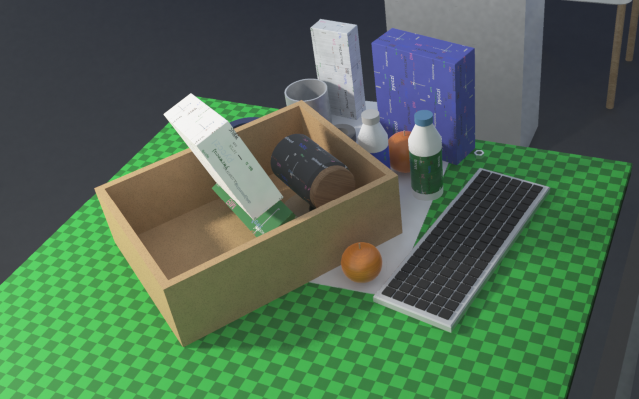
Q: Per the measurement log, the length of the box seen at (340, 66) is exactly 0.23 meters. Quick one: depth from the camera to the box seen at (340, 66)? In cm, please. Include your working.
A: Real size = 23.0 cm (as stated)
Opposite edges: (333, 21), (343, 116)
Apparent size = sqrt((343 - 333)**2 + (116 - 21)**2) = 96 px
Focal length ~ 790 px
Depth = focal length * real size / apparent size = 790 * 23.0 / 96 = 189.3 cm
